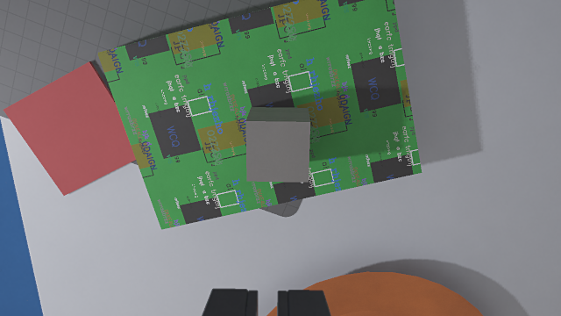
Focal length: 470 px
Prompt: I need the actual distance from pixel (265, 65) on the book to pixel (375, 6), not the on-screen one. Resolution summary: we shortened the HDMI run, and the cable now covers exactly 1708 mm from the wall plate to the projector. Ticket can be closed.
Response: roughly 83 mm

